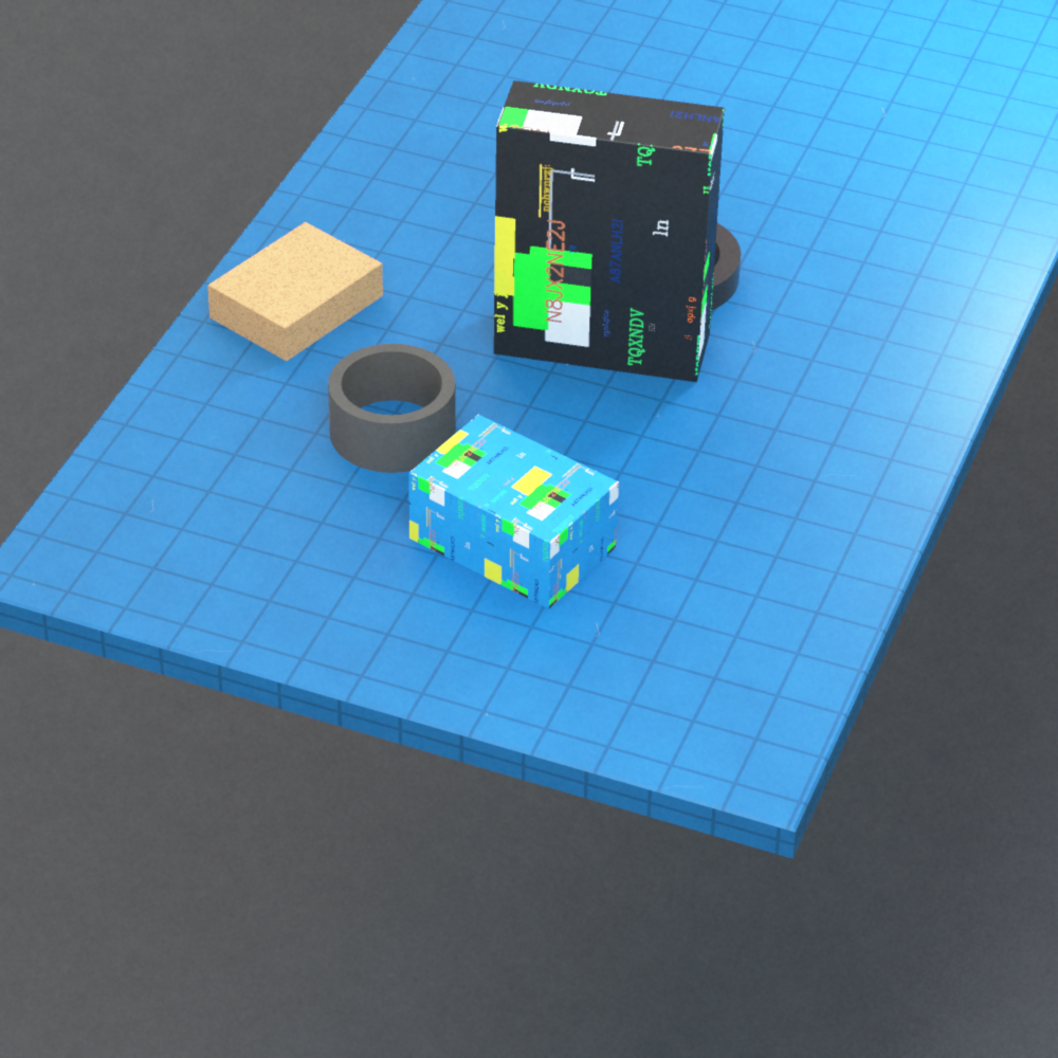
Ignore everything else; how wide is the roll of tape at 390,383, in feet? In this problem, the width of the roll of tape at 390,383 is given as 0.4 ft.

0.4 ft.

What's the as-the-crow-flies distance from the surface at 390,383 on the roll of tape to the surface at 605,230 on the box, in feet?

0.9 ft.

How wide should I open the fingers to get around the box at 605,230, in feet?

0.7 ft.

